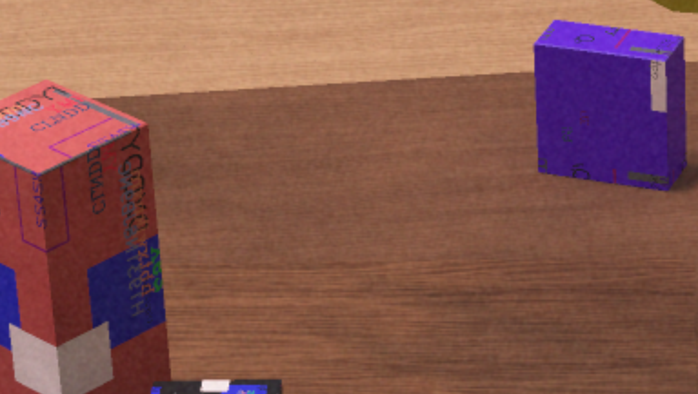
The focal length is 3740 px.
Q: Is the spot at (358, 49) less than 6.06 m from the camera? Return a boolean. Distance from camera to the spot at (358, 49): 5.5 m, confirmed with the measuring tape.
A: true
